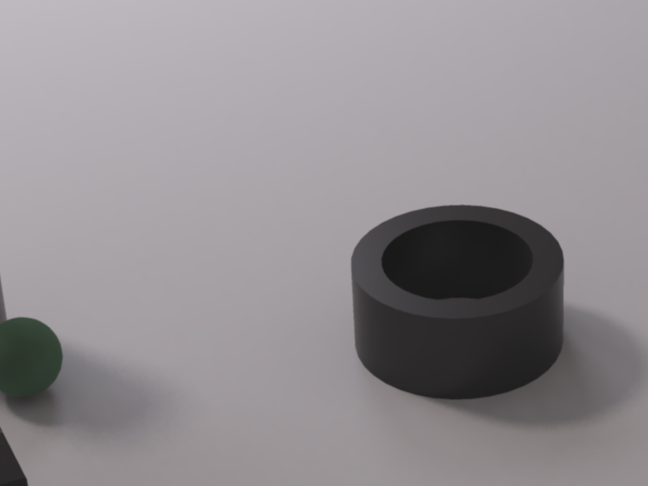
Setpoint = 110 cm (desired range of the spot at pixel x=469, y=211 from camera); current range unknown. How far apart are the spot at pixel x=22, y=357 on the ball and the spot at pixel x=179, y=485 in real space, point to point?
10.7 cm

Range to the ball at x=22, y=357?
106 cm

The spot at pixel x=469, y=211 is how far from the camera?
112.3 cm

